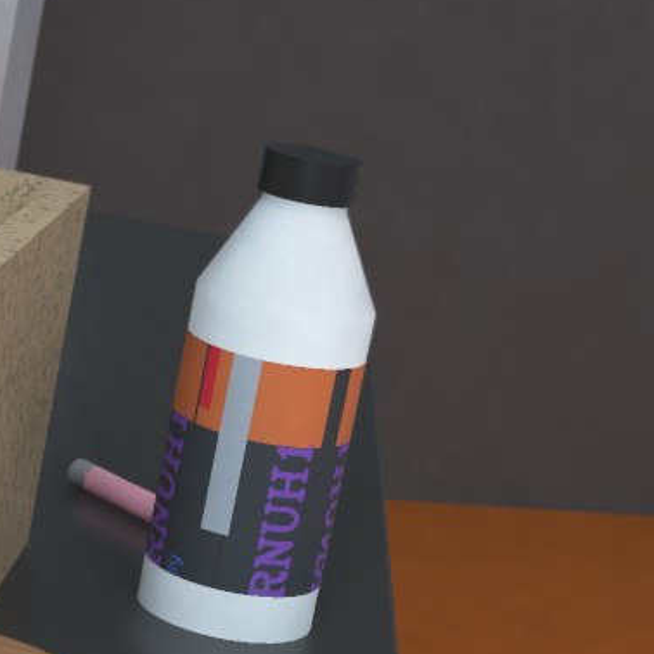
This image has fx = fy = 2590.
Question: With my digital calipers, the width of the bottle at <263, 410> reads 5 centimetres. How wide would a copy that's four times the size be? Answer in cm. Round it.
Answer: 20 centimetres

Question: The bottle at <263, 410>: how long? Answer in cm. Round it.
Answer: Roughly 14 centimetres

